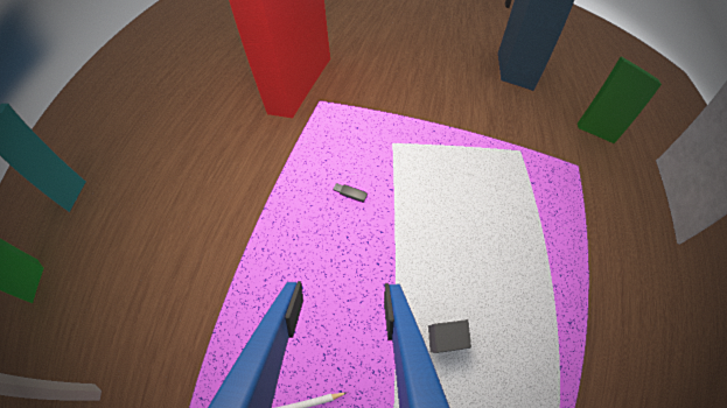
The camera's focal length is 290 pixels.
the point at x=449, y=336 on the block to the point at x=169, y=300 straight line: 113 centimeters
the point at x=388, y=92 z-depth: 145 centimeters
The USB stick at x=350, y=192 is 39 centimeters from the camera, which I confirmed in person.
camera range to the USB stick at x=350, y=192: 39 centimeters
